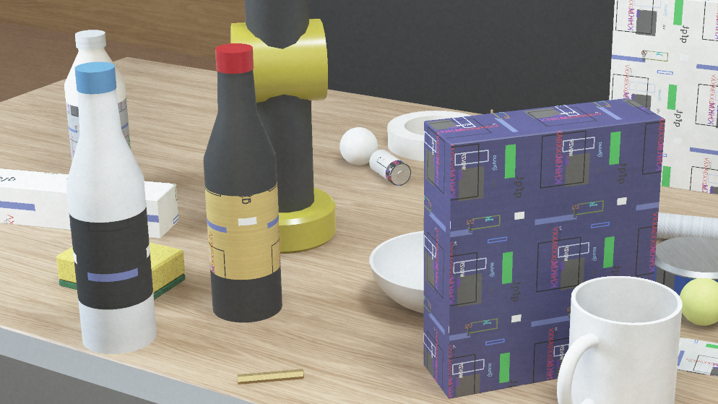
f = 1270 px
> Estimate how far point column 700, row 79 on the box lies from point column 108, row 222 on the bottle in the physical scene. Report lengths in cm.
About 64.1 centimeters
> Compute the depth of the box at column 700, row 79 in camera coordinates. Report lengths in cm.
About 130 centimeters
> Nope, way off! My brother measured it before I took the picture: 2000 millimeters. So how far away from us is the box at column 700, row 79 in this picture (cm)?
200 centimeters
